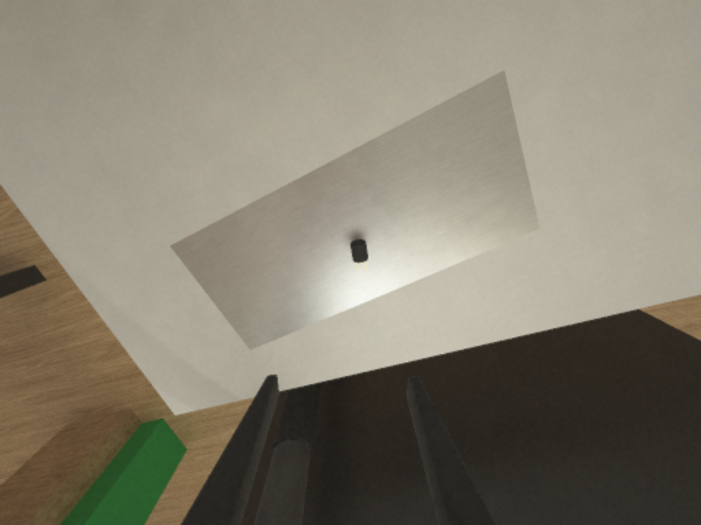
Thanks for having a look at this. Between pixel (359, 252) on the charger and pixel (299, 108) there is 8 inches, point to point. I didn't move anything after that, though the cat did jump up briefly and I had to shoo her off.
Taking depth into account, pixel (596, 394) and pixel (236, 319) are 31 inches apart.
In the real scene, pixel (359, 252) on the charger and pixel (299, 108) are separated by 8 inches, point to point.
